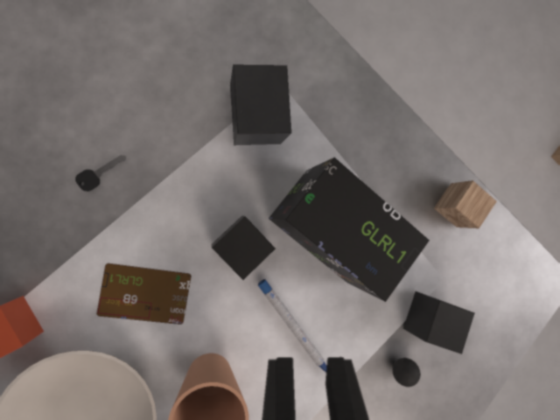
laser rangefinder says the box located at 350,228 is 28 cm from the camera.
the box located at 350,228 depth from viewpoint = 28 cm
